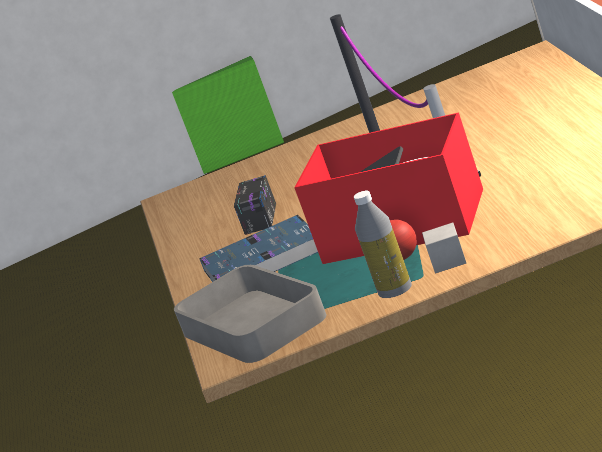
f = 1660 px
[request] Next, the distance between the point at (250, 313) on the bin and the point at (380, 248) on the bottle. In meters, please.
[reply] approximately 0.32 m
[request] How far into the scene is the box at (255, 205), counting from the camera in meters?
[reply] approximately 3.47 m
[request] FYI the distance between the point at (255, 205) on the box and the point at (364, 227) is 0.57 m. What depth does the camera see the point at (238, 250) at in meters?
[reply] approximately 3.38 m
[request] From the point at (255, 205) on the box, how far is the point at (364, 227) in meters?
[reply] 0.57 m
